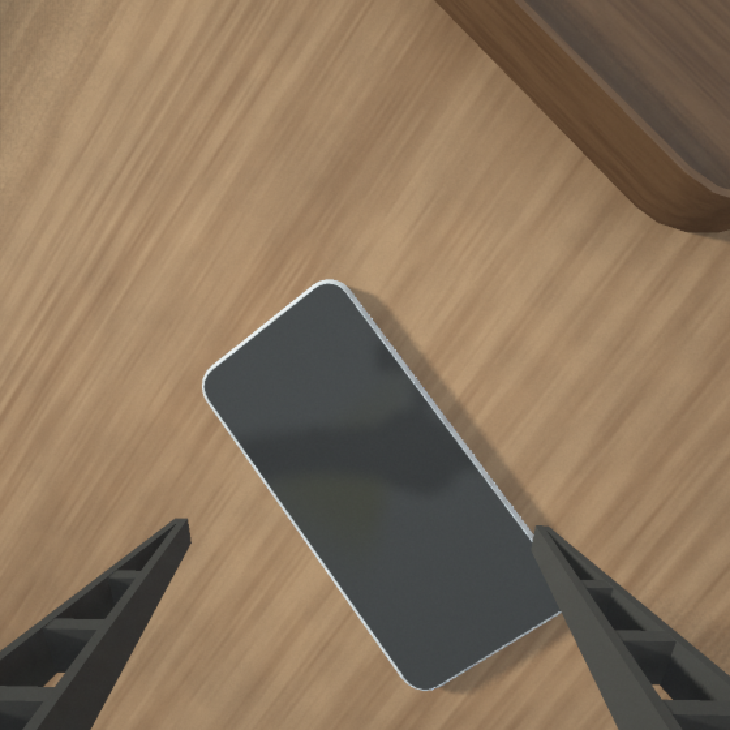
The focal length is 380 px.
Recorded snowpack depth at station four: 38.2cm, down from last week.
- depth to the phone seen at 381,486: 15cm.
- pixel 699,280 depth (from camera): 14.2cm.
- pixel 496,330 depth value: 15.1cm.
